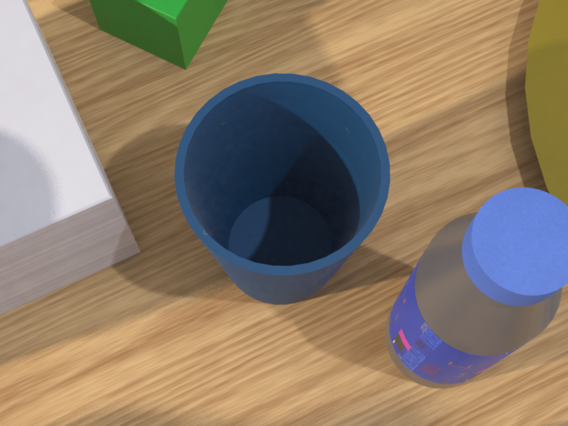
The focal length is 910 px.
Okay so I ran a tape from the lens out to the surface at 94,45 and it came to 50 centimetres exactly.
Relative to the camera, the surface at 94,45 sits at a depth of 50 centimetres.
